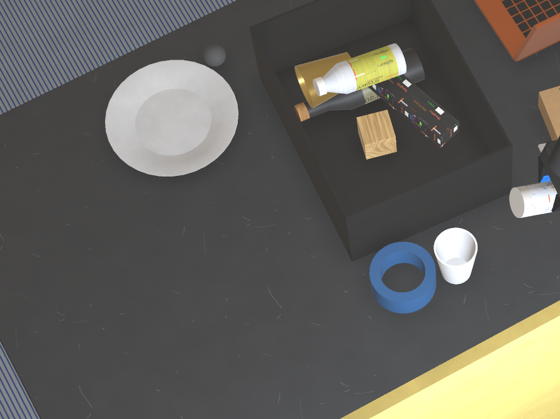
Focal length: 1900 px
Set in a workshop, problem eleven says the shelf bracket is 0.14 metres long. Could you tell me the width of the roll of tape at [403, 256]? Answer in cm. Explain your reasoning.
Distance from the camera ≈ 315.4 cm
Edges: (370, 277), (435, 277)
Span in pixels = 435 - 370 = 65 px
Physical span = distance from the camera · span in pixels / focal length = 315.4 · 65 / 1900 = 10.8 cm
